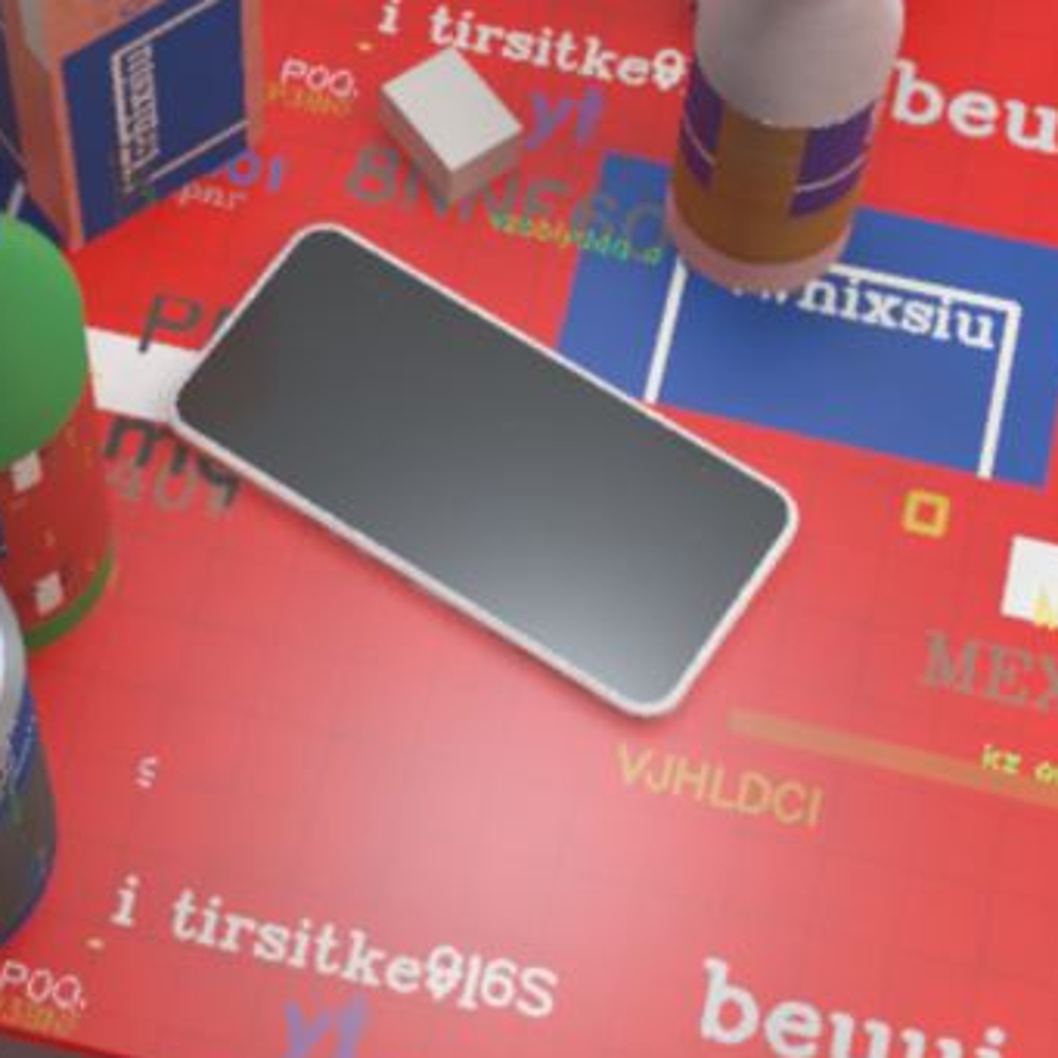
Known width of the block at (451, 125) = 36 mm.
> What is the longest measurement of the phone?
153 mm
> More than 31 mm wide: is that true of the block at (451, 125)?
yes
